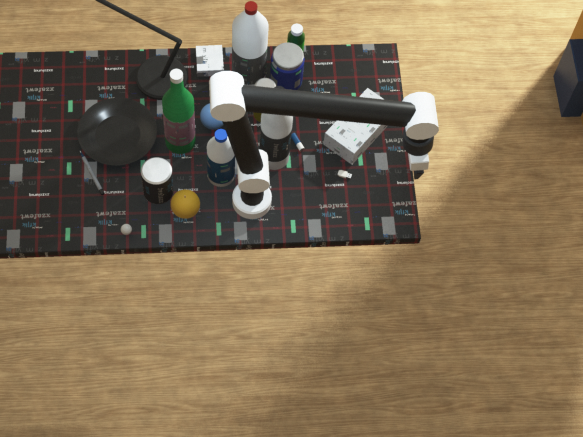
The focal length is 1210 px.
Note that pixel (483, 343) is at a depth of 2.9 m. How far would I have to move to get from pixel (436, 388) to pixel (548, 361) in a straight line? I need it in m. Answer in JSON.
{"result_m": 0.28}
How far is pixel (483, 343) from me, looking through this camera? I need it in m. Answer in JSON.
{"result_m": 2.9}
